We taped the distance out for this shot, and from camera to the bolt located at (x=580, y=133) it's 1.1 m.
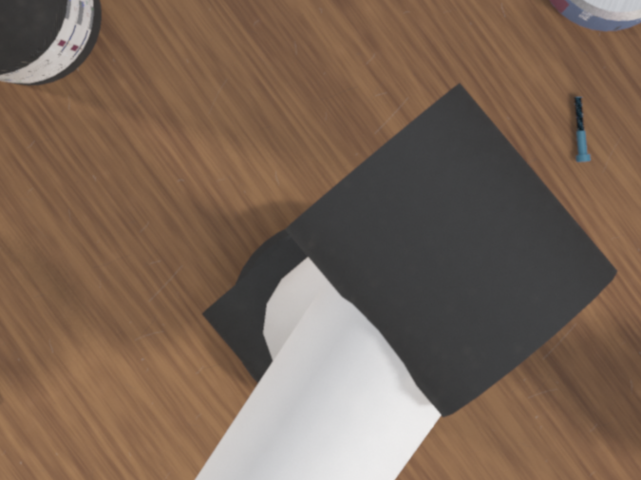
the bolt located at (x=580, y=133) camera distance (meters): 1.1
